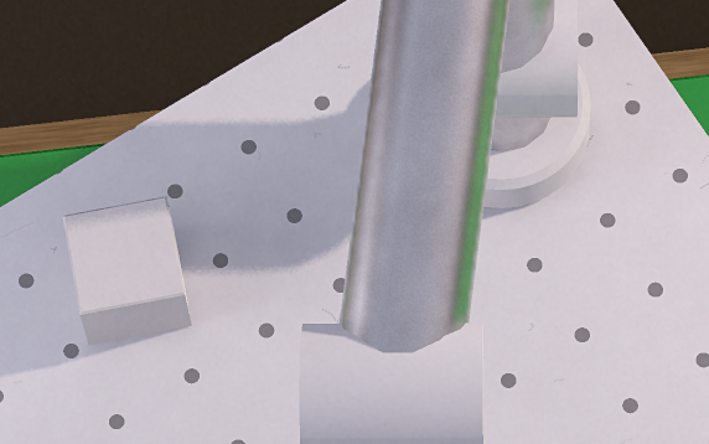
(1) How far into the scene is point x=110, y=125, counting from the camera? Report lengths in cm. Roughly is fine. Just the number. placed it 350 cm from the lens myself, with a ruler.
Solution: 350
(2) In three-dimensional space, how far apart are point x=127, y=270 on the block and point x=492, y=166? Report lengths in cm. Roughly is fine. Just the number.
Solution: 22
